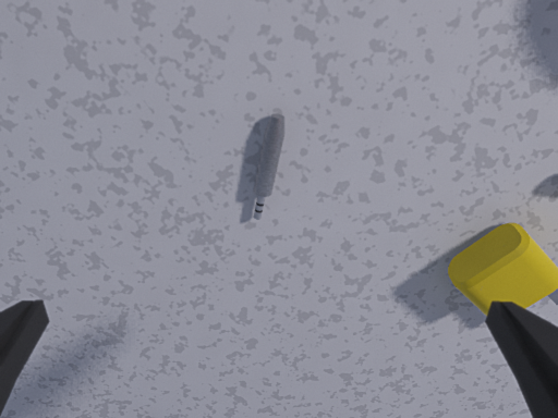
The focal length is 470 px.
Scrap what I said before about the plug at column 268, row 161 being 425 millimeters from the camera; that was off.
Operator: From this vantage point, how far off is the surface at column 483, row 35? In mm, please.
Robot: 178
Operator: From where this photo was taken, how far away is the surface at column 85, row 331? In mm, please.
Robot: 254
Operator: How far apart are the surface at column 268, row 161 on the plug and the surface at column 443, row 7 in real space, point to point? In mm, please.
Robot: 87
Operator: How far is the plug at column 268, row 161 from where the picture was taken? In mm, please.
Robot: 195
